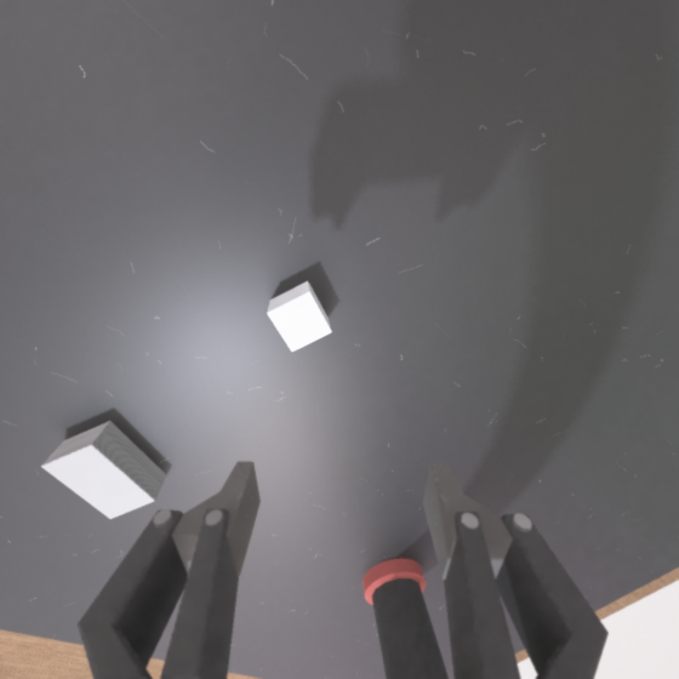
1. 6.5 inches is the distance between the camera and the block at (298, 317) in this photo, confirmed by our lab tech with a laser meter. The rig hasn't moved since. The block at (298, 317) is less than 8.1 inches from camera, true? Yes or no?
yes
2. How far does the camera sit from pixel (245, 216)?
approx. 6.3 inches
